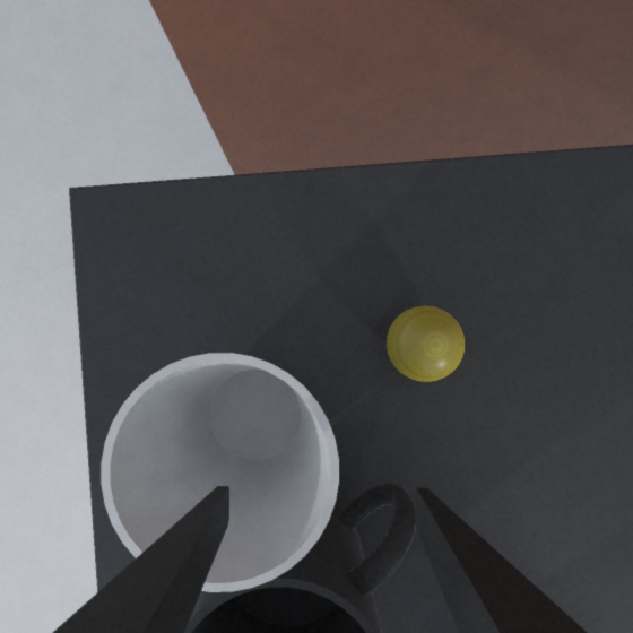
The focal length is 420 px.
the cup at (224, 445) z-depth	23.6 cm
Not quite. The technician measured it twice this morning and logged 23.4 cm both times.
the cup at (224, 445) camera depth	23.4 cm
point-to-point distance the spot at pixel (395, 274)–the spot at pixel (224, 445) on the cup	13.6 cm
